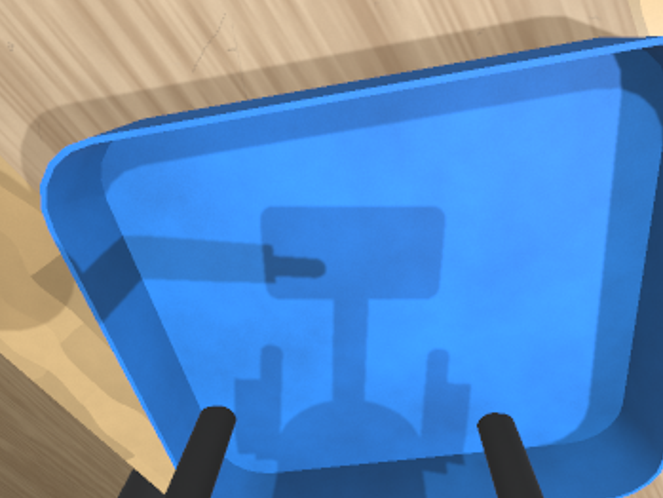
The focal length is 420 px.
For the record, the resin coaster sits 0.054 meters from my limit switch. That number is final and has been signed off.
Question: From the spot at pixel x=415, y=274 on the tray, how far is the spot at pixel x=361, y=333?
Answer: About 0.041 meters.

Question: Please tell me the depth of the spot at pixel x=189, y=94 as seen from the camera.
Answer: Close to 0.165 meters.

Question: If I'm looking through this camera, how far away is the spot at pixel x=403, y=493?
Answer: 0.226 meters or so.

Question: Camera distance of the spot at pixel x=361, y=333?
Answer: Close to 0.206 meters.

